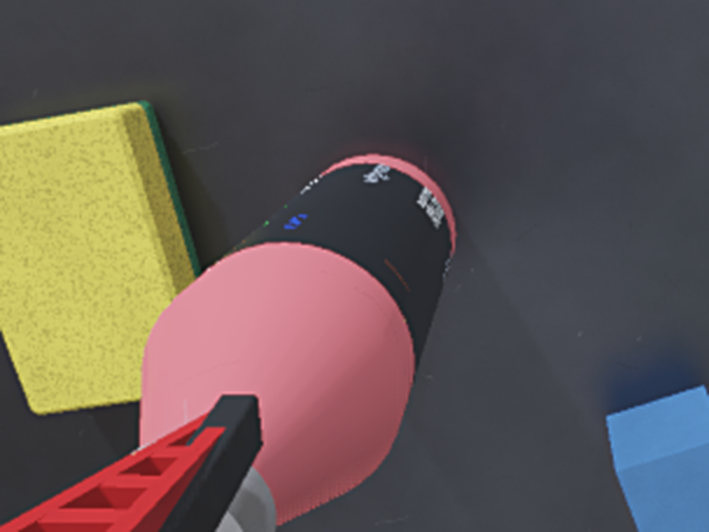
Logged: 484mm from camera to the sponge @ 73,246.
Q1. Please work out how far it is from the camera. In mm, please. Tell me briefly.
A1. 484mm, as you mentioned.

